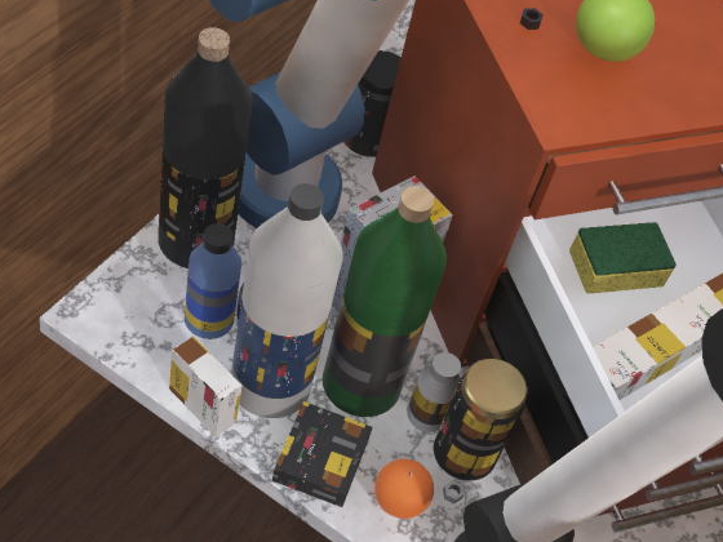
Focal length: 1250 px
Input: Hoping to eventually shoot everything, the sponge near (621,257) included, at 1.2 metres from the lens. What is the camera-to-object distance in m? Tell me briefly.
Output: Somewhere near 1.24 metres.
